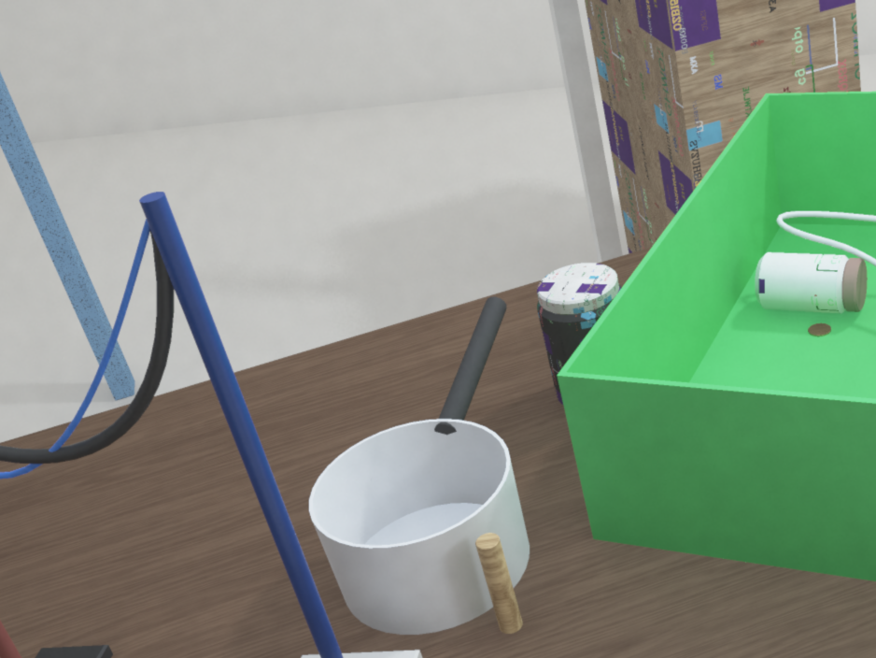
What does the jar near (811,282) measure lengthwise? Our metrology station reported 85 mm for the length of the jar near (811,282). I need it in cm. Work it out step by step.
Real span = 8.5 cm, as given
So the length is 8.5 cm.
